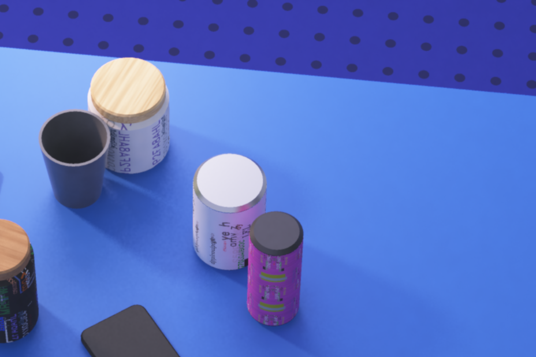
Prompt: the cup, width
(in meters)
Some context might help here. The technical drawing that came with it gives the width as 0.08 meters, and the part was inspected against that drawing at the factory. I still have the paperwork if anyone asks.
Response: 0.08

